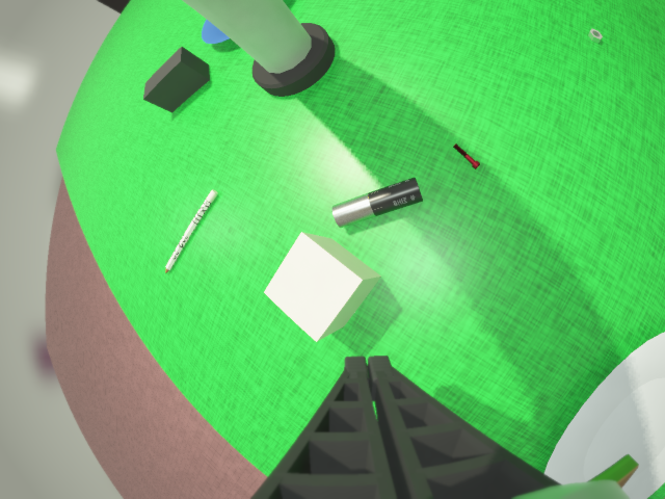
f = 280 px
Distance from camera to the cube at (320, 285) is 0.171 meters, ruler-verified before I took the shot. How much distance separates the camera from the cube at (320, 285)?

0.171 meters

